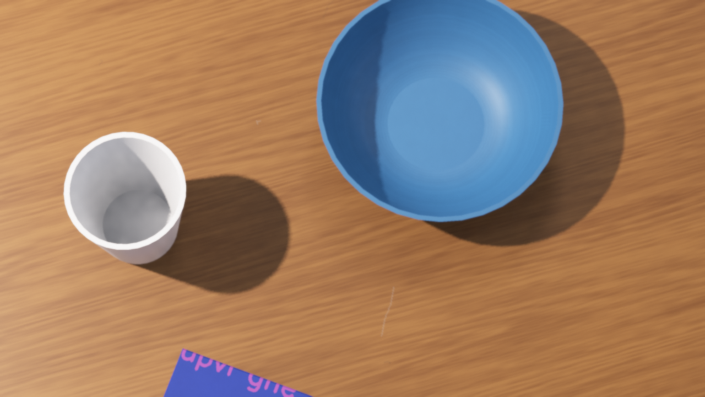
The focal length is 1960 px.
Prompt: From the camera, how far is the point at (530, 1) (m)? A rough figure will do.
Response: Roughly 1.3 meters.

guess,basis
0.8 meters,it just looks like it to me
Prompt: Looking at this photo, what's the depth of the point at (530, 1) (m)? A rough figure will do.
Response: Roughly 1.3 meters.

